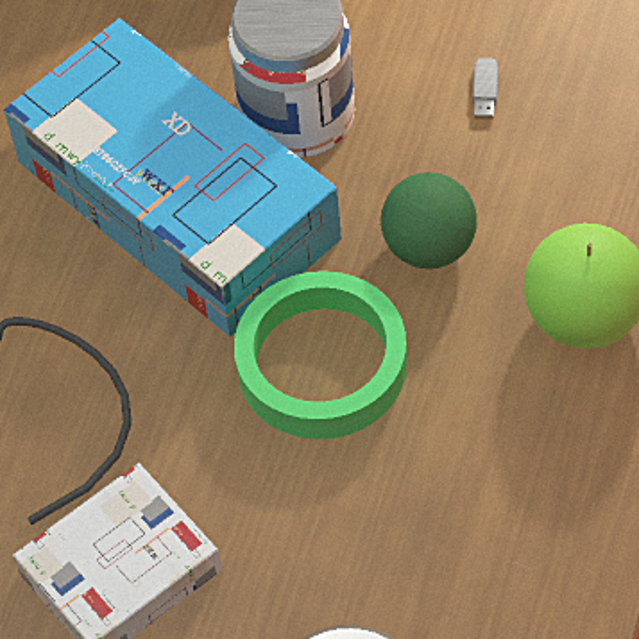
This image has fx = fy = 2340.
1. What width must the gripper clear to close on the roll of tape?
0.1 m
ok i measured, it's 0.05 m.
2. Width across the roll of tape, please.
0.05 m
